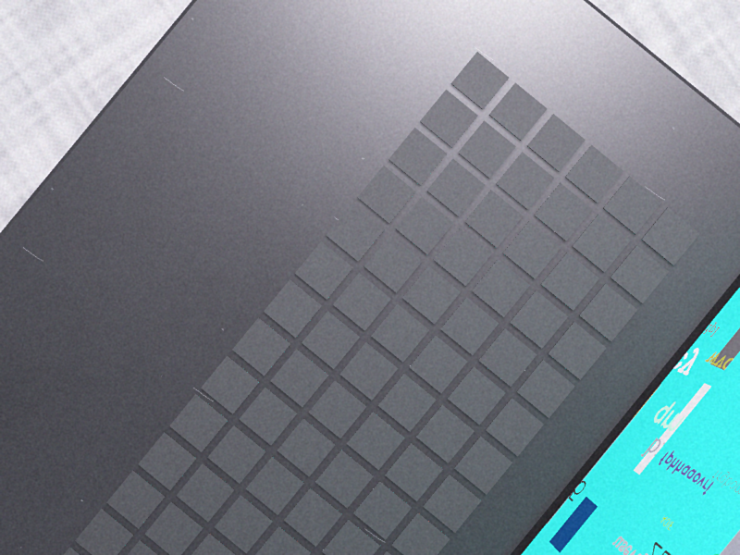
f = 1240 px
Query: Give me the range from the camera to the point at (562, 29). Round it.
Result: 19 inches
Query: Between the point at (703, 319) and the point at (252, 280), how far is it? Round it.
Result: 7 inches
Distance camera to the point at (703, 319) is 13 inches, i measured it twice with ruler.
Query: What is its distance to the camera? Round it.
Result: 13 inches
